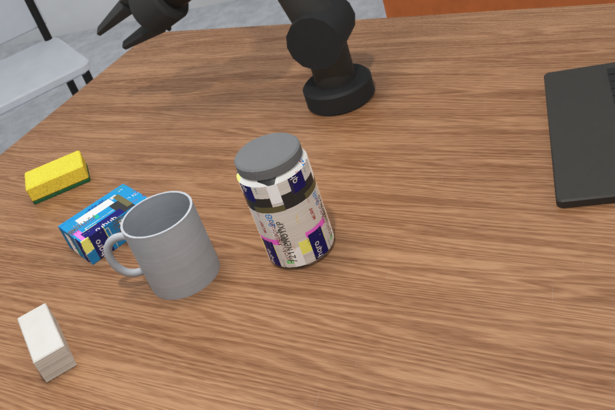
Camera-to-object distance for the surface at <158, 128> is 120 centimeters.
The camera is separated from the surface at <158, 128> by 120 centimeters.
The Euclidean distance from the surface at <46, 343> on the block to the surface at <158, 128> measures 47.9 centimeters.
